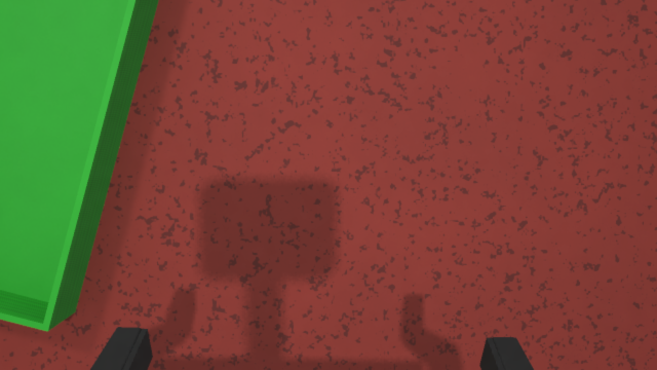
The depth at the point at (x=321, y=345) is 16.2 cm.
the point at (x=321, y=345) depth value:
16.2 cm
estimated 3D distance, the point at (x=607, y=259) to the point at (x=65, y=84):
18.5 cm
